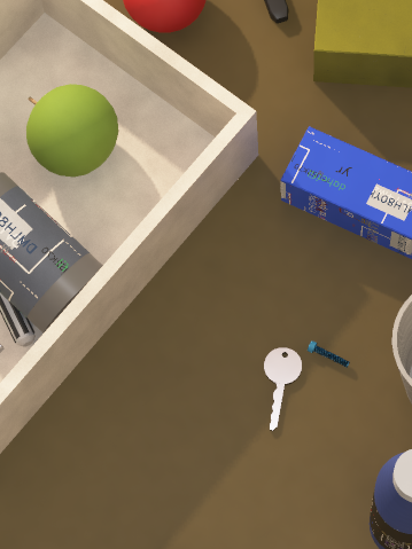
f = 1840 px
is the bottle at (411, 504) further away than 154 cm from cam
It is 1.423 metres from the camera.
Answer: no
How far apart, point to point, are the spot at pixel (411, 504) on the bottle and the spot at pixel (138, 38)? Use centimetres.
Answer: 49.5 cm
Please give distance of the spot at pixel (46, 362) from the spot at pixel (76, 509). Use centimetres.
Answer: 13.5 cm
